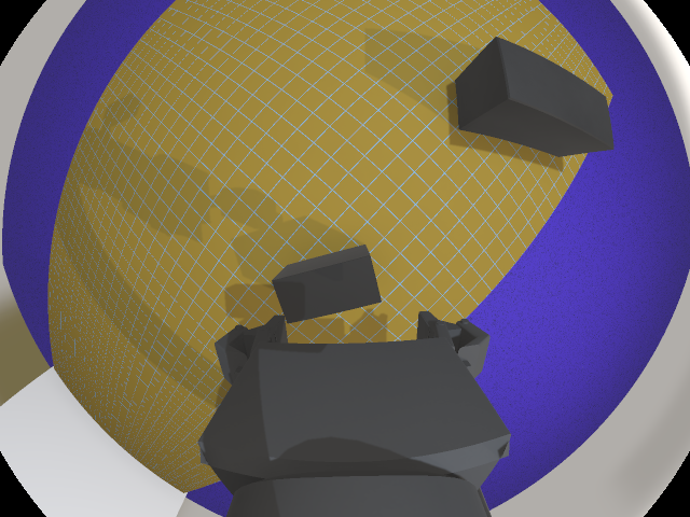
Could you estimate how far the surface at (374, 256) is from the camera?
about 251mm
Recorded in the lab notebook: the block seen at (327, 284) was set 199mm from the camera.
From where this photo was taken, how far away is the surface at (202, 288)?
about 262mm
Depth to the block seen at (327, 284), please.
199mm
